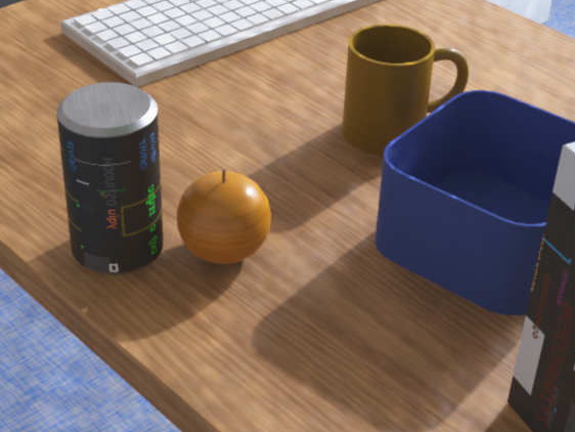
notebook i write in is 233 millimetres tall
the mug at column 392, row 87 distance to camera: 877 millimetres.
